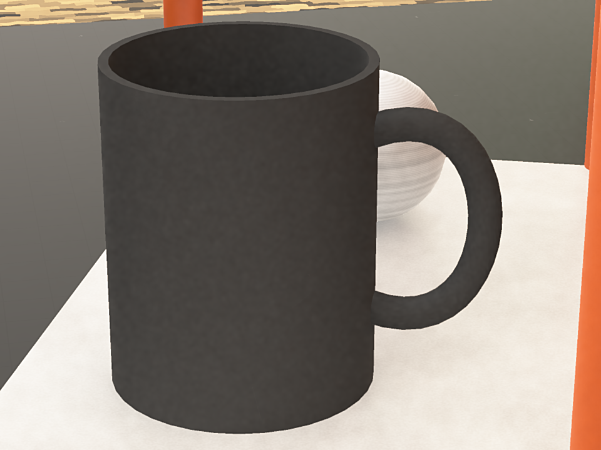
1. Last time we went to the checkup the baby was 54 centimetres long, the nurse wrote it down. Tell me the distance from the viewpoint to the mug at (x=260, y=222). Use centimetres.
45.1 centimetres
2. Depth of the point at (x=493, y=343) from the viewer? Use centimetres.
53 centimetres
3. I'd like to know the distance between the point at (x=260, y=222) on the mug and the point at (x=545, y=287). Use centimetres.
15.4 centimetres
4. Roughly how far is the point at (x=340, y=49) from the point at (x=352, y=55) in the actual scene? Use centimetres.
0.7 centimetres
